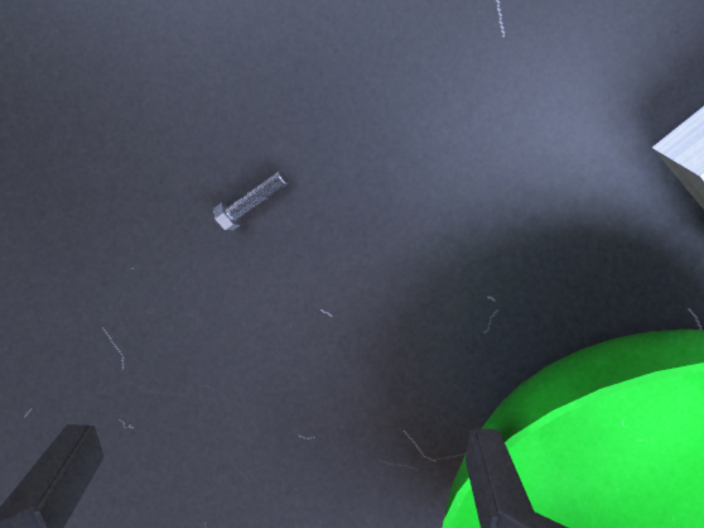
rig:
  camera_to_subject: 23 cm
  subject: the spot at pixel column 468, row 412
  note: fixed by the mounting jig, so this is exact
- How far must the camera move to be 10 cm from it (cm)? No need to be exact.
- 13 cm.
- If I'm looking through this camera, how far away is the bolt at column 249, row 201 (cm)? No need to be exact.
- 18 cm.
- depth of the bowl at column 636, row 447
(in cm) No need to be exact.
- 23 cm.
